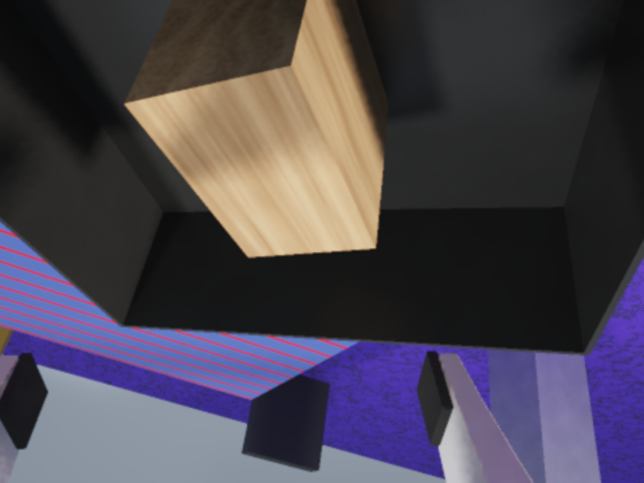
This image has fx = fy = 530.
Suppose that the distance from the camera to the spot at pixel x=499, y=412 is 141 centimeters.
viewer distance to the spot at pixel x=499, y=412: 141 centimeters.
